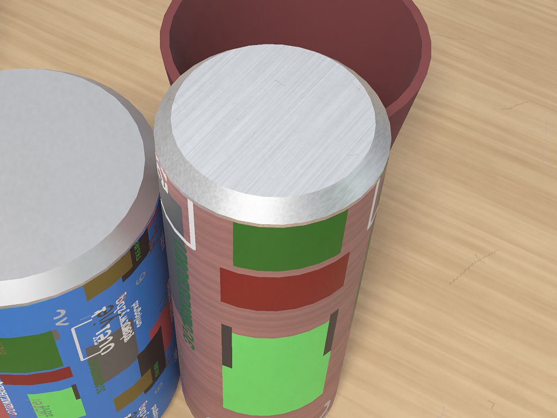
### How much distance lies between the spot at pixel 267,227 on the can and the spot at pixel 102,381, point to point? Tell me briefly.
I'd say 8.4 cm.

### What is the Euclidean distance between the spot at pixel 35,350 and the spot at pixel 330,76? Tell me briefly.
Straight line: 9.7 cm.

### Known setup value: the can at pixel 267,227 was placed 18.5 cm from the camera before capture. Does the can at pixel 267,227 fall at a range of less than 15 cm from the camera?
No.

